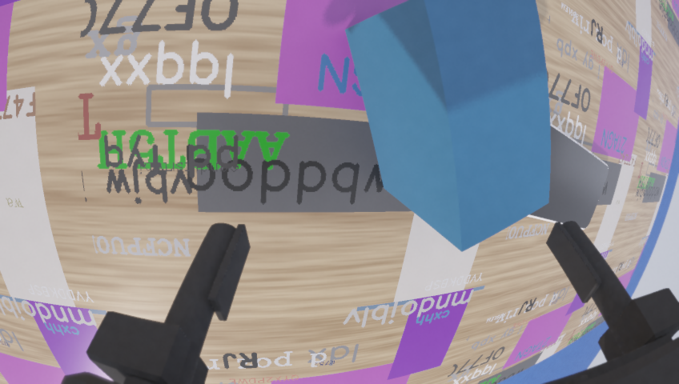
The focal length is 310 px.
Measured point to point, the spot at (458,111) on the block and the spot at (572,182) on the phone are 20.7 centimeters apart.
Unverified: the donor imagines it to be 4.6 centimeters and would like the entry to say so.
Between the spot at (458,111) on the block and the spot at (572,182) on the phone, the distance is 20.7 centimeters.
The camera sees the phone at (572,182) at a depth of 21.3 centimeters.
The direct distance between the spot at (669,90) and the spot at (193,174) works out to 61.6 centimeters.
